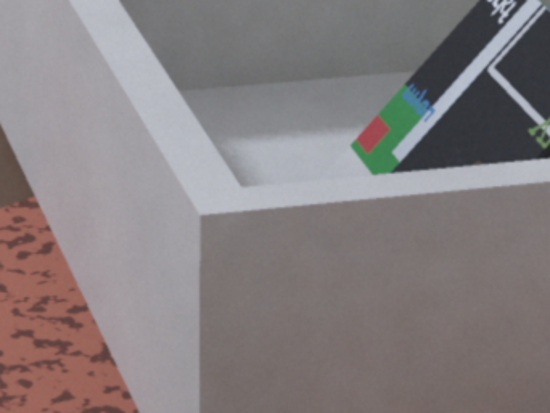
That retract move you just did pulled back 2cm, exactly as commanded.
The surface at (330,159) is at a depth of 76.9cm.
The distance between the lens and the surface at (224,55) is 81.6cm.
